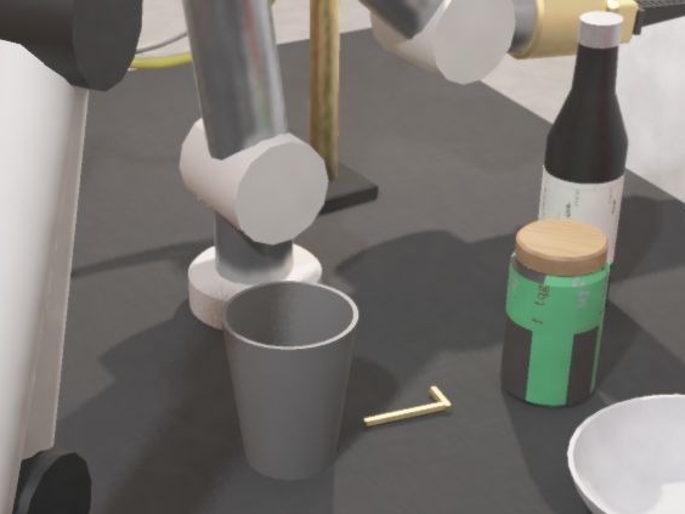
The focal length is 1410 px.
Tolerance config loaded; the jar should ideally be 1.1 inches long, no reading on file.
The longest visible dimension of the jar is 5.2 inches.
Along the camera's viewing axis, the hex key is 39.4 inches out.
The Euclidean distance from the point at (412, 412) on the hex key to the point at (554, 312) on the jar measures 4.7 inches.
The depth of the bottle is 40.8 inches.
